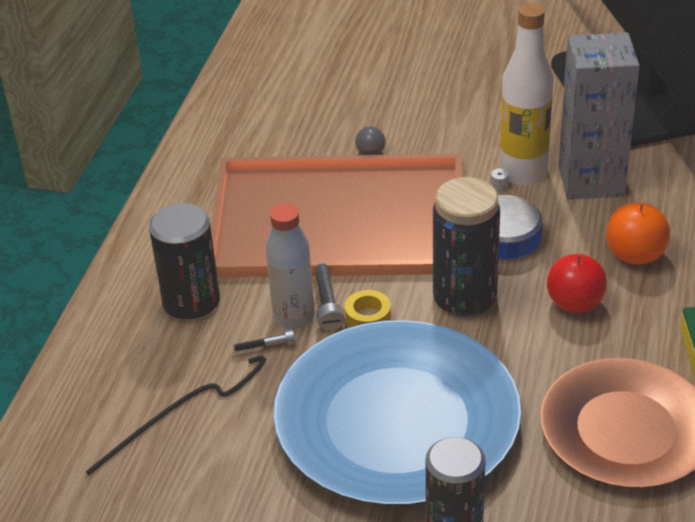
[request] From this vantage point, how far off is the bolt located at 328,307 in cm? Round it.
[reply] 155 centimeters
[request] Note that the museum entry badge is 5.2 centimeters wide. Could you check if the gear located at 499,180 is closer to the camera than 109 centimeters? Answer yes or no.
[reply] No
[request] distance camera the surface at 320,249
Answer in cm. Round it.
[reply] 167 centimeters
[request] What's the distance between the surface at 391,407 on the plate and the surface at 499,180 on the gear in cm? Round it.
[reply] 38 centimeters
